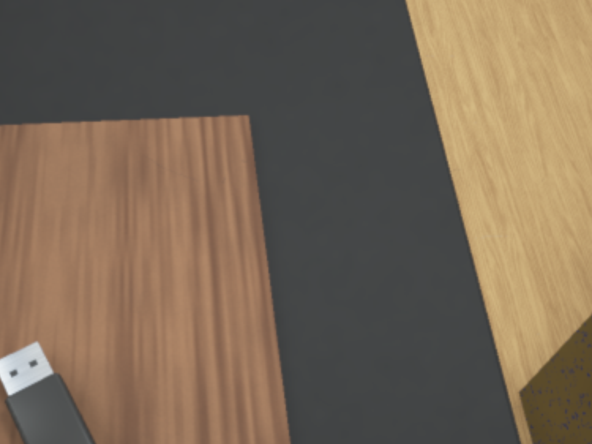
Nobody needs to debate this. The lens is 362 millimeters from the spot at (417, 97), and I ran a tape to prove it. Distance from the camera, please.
362 millimeters.

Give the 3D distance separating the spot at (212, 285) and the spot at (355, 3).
204 millimeters.

